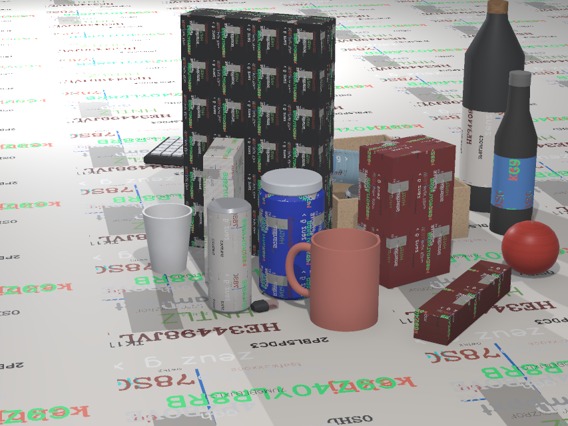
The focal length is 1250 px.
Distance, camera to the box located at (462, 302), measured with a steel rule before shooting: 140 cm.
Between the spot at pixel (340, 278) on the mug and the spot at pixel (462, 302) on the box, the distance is 14 cm.
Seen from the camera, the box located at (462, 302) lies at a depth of 140 cm.
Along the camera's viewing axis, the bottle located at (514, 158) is 167 cm out.
